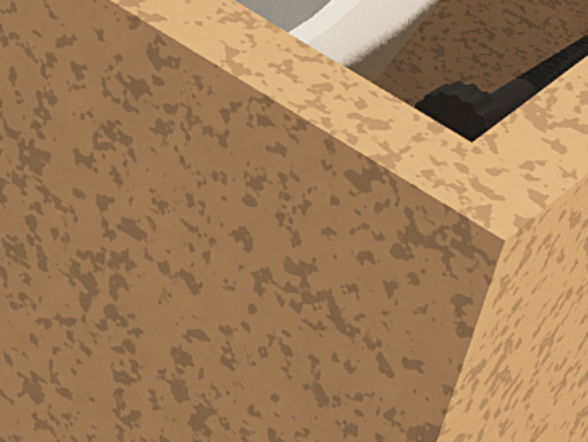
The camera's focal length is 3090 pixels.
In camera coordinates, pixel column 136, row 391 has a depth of 12 inches.
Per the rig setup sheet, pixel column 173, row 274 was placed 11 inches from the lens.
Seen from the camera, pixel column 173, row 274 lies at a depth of 11 inches.
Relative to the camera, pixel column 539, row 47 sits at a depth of 23 inches.
